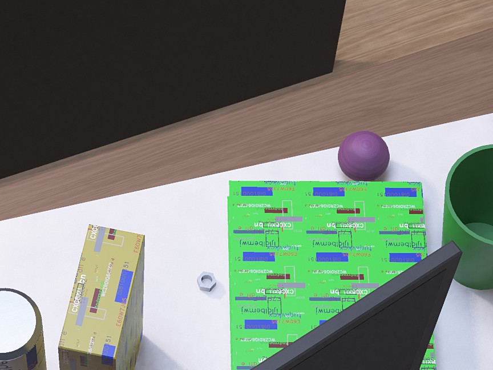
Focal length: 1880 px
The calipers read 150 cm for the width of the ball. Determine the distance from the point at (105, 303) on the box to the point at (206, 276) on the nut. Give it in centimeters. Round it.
roughly 21 cm
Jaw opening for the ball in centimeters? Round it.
I think there's been a mix-up: it looks like 4 cm, not 150 cm.
